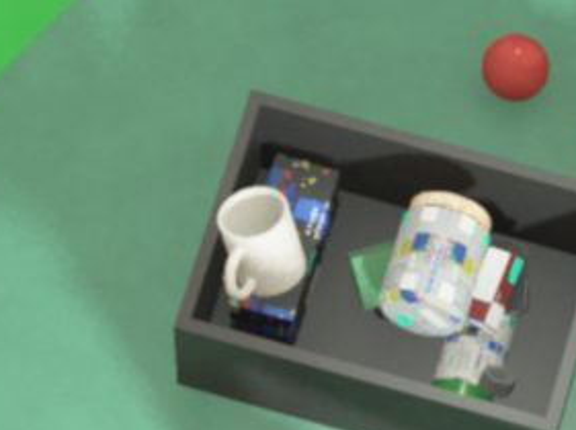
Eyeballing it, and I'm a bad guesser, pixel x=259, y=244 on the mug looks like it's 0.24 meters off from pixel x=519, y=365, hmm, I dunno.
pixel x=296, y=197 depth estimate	3.71 meters
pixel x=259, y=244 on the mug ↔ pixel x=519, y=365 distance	0.33 meters
